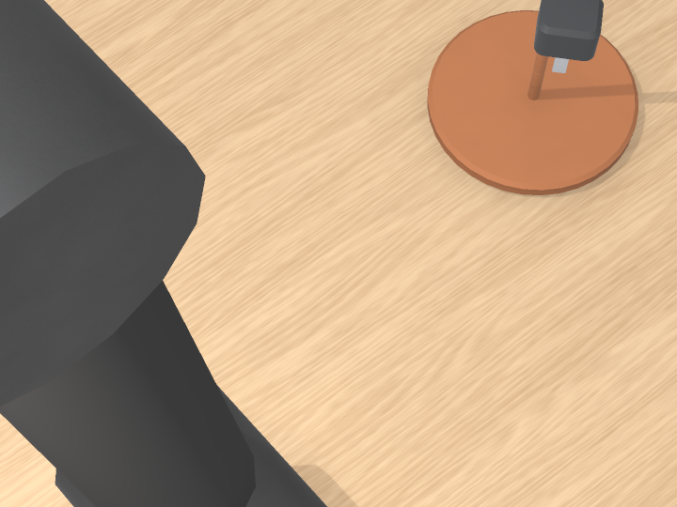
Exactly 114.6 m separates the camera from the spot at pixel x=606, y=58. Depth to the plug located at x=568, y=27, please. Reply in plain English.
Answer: Approximately 71.2 centimetres.
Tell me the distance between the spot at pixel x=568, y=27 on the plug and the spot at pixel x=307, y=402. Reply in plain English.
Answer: That's roughly 40.7 centimetres.
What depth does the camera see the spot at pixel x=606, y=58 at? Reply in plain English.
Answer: Roughly 114.6 centimetres. The 114.6 m figure must have the wrong number or unit.
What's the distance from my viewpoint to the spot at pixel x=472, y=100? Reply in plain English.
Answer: Roughly 112.9 centimetres from the viewpoint.
